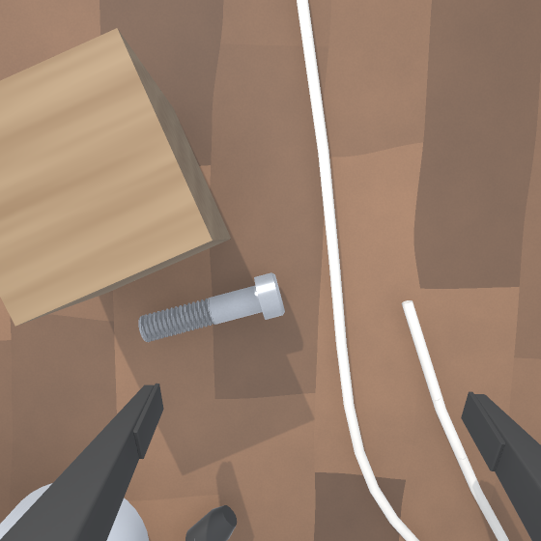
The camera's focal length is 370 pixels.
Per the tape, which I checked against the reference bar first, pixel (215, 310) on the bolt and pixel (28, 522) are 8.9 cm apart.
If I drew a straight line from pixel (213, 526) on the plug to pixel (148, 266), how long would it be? 13.7 cm.
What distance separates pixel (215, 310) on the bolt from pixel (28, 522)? 8.9 cm.
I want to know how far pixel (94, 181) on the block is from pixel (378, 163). 12.1 cm.
